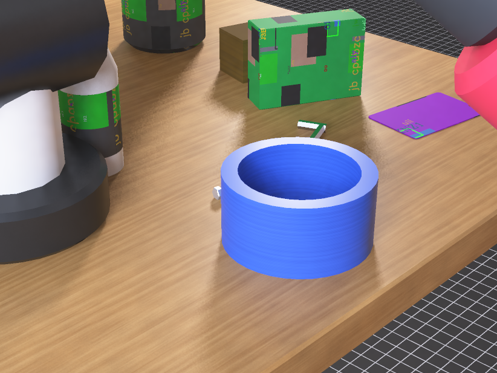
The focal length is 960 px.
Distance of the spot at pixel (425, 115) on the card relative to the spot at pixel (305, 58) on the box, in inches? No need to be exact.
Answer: Just about 4 in.
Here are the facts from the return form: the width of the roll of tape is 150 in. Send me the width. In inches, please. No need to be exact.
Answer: 150 in can't be right. It looks like about 4 in.
